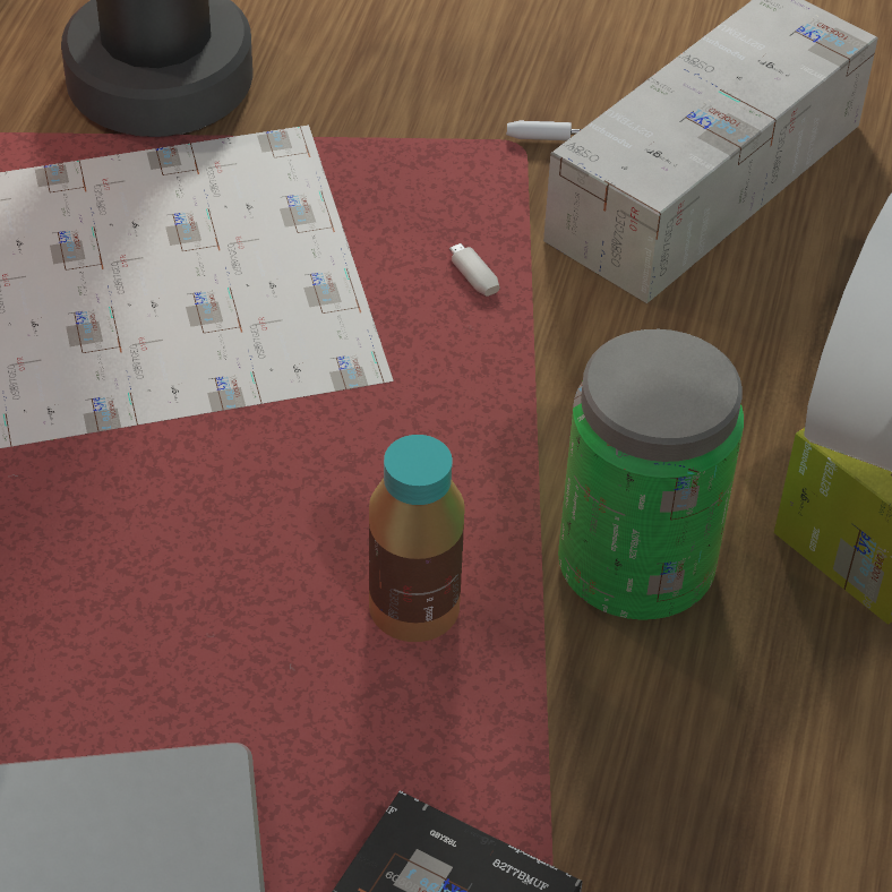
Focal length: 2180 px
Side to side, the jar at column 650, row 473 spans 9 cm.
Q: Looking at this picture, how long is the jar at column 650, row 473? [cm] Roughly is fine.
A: 17
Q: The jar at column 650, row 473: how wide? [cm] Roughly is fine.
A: 9
